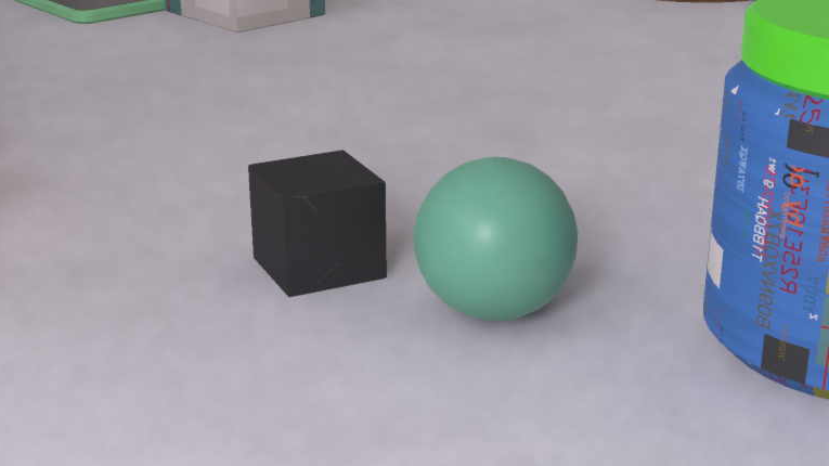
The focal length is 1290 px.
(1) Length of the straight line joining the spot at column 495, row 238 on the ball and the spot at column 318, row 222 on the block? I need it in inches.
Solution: 2.6
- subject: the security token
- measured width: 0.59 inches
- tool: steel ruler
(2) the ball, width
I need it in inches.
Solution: 1.9
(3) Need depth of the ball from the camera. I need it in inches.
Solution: 14.3
